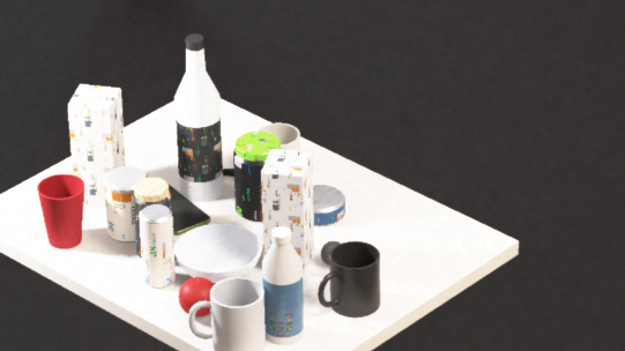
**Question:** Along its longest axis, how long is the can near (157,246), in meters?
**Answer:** 0.14

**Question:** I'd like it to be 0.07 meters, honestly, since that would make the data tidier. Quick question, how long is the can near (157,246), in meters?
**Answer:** 0.14

